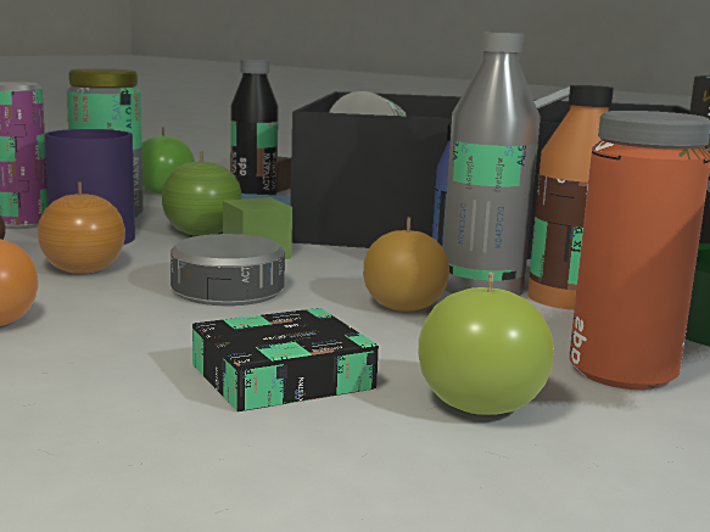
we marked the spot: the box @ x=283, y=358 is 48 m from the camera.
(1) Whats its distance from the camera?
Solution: Roughly 47.8 centimeters. The 48 m figure must have the wrong number or unit.
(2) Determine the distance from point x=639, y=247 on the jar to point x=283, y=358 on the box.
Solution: 20.2 centimeters
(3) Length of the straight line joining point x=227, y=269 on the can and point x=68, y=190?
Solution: 22.1 centimeters
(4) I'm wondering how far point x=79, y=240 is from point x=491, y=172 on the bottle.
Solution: 31.1 centimeters
